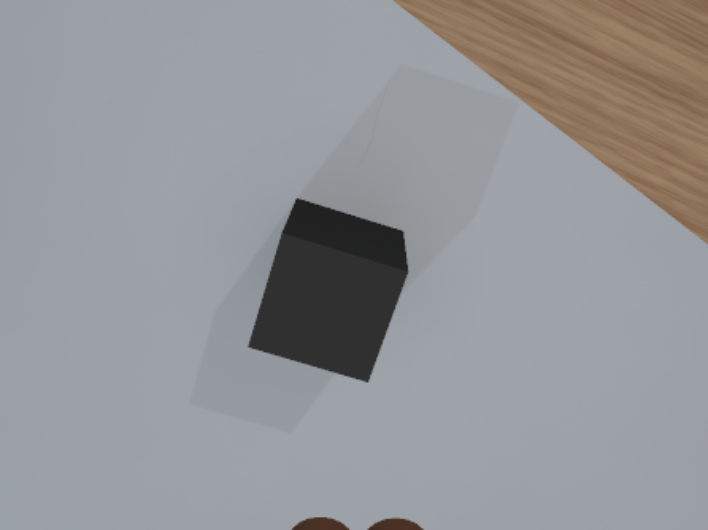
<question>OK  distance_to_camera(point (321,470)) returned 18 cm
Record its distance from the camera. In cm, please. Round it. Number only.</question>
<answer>18</answer>
